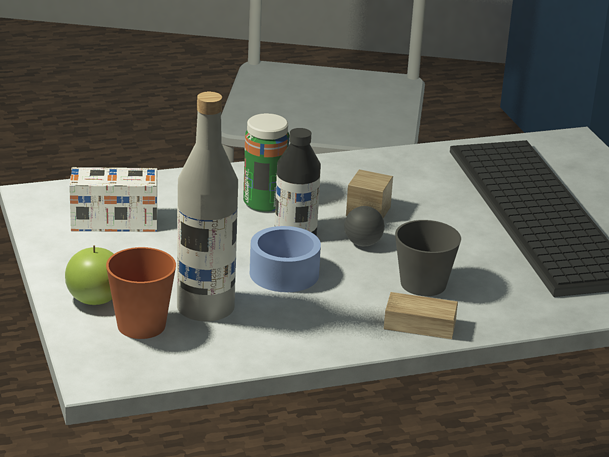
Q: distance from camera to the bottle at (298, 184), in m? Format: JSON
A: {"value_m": 2.17}
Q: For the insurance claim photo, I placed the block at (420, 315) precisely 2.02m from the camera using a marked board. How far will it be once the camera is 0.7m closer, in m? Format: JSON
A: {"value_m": 1.32}
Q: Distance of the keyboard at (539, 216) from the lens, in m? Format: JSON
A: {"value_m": 2.29}
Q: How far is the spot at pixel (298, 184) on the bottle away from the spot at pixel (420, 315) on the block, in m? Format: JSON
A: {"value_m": 0.28}
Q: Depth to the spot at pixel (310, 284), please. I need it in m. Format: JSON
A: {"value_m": 2.12}
